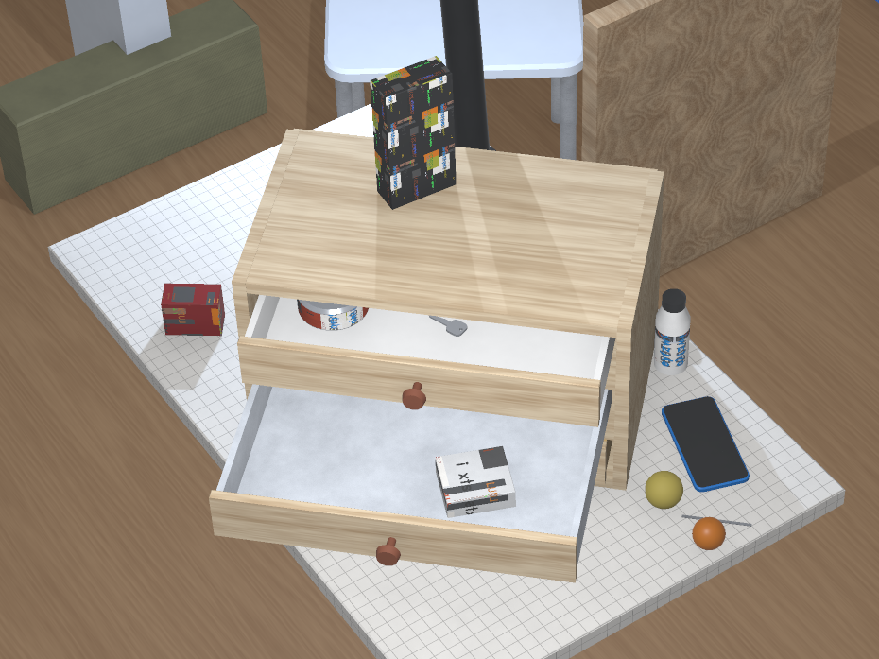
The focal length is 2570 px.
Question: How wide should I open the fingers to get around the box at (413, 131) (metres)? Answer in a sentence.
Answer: For the box at (413, 131), the width is 0.1m.

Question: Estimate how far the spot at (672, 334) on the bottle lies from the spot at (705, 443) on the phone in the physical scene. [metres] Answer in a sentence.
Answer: In the real scene, the spot at (705, 443) on the phone and the spot at (672, 334) on the bottle are separated by 0.15m, point to point.

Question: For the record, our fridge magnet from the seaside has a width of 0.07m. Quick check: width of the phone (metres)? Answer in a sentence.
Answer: Measured across, the phone comes to 0.07m.

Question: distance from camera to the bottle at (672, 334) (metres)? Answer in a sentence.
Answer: The distance from the camera to the bottle at (672, 334) is 3.19m.

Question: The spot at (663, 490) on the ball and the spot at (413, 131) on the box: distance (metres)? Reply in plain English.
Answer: Straight-line distance, the spot at (663, 490) on the ball to the spot at (413, 131) on the box: 0.52m.

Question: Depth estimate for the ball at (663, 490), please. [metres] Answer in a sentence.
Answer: Seen from the camera, the ball at (663, 490) lies at a depth of 3.06m.

